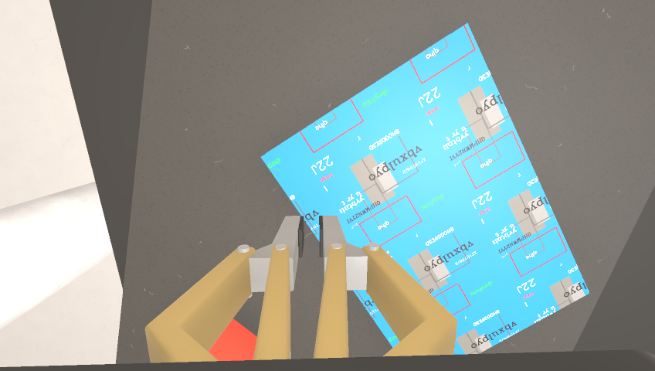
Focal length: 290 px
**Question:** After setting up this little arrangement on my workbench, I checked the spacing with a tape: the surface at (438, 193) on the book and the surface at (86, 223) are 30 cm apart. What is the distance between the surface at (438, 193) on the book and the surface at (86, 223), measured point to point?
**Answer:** 30 cm.

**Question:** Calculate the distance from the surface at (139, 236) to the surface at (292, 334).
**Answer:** About 13.1 cm.

